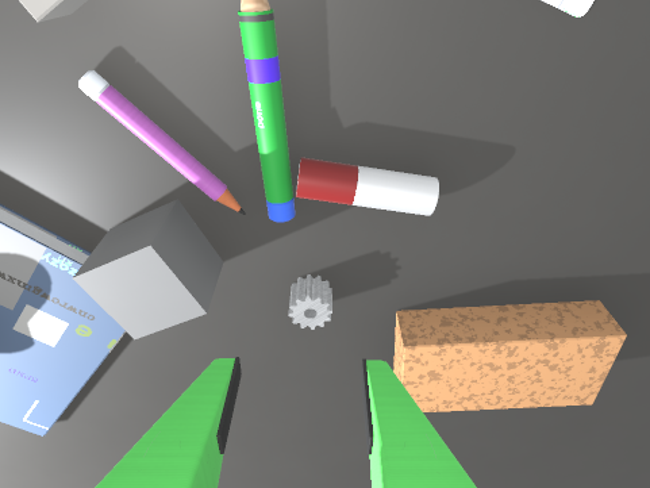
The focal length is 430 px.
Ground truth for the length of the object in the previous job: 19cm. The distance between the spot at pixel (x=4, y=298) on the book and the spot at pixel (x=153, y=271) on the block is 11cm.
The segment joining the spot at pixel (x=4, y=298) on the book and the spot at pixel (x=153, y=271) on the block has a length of 11cm.
